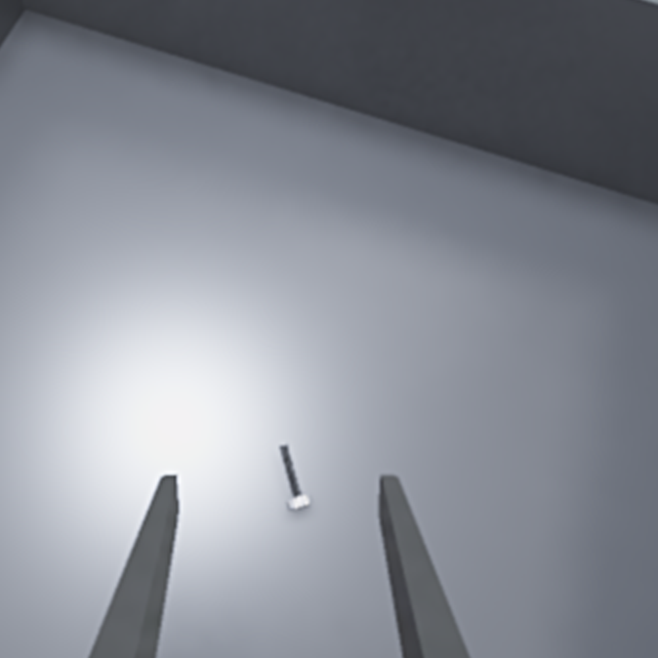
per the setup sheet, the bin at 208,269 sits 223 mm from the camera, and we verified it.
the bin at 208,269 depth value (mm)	223
